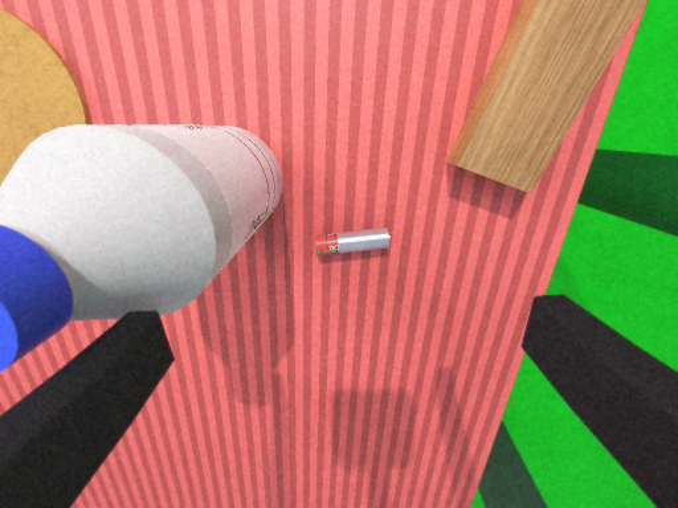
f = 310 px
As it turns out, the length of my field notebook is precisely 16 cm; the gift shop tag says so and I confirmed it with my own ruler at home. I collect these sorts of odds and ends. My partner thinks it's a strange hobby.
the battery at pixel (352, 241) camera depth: 20.5 cm
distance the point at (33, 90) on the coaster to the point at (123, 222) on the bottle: 18.6 cm
